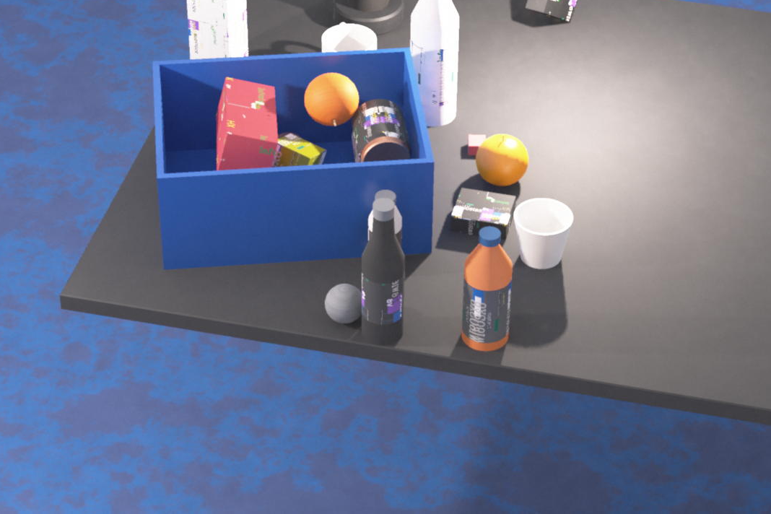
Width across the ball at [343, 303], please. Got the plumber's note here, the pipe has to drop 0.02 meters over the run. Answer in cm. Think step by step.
Distance: about 300.2 cm
Endpoints: (325, 303), (361, 303)
Size in pixels = 361 - 325 = 36 px
Focal length: about 2110 px
True size = distance * size in pixels / focal length = 300.2 * 36 / 2110 = 5.1 cm
